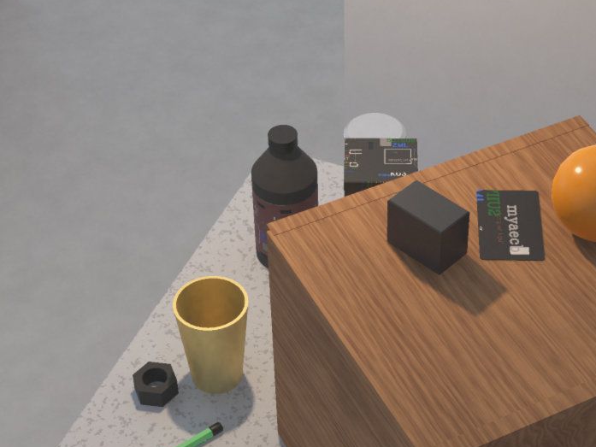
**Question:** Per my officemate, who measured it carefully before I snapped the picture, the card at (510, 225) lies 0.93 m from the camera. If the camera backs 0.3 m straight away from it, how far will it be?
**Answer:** 1.23 m

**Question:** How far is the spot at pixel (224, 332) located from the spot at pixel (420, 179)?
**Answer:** 0.18 m

